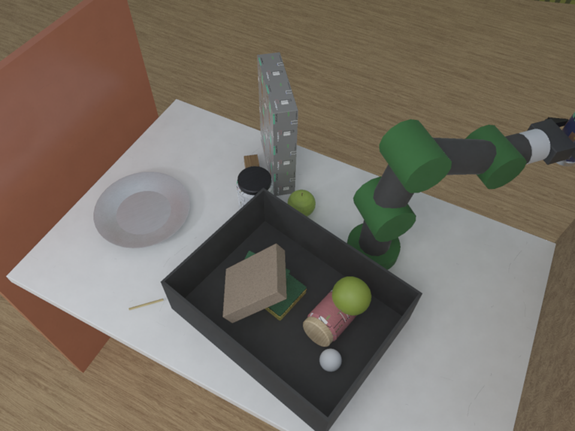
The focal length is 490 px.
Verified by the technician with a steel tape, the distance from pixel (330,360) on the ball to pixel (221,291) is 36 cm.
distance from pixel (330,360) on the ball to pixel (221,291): 36 cm
